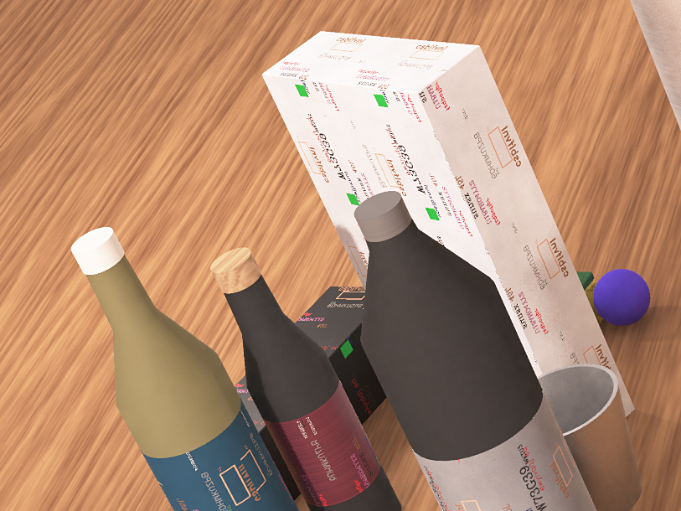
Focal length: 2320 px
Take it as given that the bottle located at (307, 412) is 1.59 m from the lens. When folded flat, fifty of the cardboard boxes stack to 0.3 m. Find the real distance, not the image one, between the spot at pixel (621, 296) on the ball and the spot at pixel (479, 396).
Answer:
0.38 m
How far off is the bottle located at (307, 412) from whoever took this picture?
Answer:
1.59 m
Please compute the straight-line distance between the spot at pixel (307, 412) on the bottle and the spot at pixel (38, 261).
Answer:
0.79 m
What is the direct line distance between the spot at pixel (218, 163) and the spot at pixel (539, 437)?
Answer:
1.01 m
